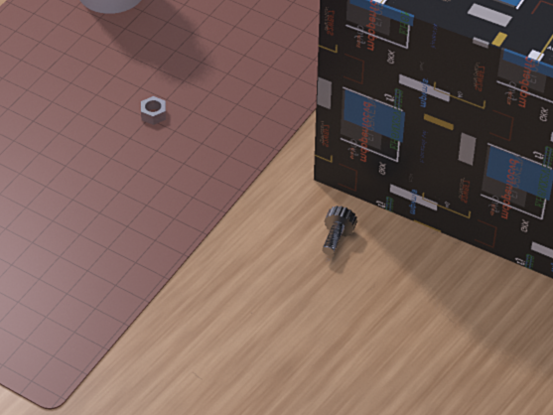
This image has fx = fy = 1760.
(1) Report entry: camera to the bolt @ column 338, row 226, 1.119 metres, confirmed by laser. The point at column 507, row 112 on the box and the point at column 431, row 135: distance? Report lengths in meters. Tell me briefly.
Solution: Straight line: 0.062 metres.
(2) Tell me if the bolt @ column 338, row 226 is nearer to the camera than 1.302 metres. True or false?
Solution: true
